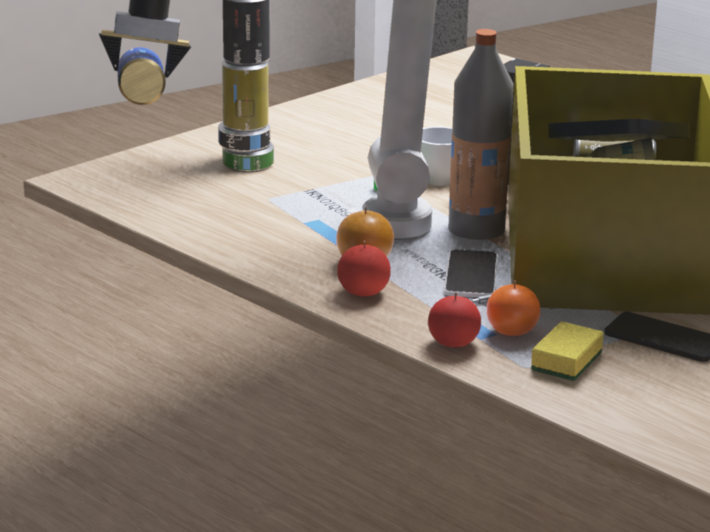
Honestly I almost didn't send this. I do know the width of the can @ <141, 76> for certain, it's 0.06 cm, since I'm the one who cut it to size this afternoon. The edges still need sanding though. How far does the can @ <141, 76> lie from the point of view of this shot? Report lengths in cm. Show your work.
0.06 cm can't be right, so I'll go by the picture.
True span: about 6.5 cm
Edges: (117, 76), (164, 76)
Span in the image = 164 - 117 = 47 px
Focal length: about 1740 px
Distance = focal length * true span / span in the image = 1740 * 6.5 / 47 = 240.6 cm
